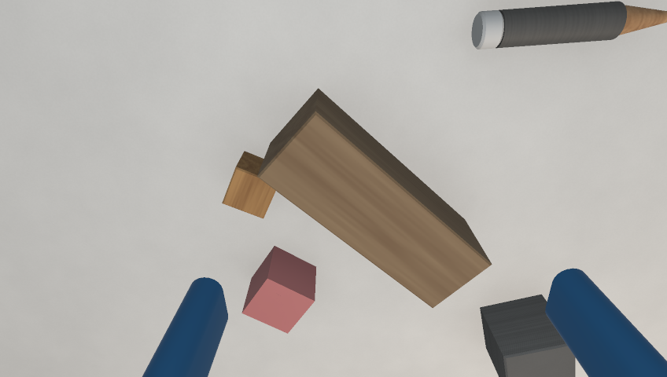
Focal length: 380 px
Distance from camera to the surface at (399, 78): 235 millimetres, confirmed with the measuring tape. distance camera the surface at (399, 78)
It's 235 millimetres, as stated.
